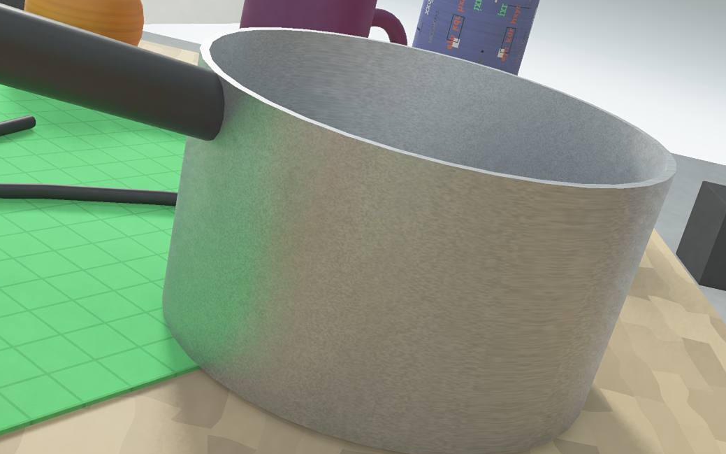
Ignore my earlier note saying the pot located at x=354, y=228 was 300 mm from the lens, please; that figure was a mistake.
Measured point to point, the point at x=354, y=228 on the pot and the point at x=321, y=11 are 240 mm apart.
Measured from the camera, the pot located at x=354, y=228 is 301 mm away.
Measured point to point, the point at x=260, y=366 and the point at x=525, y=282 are 87 mm apart.
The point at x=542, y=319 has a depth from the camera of 318 mm.
